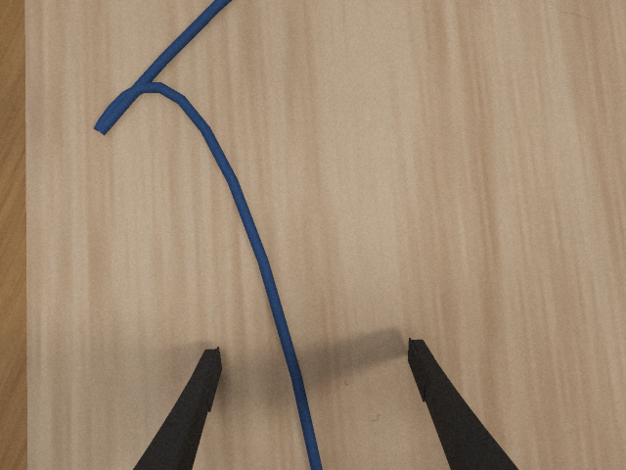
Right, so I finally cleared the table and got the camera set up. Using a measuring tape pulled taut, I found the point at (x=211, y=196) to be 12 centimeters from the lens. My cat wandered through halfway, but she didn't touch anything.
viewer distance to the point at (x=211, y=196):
12 centimeters
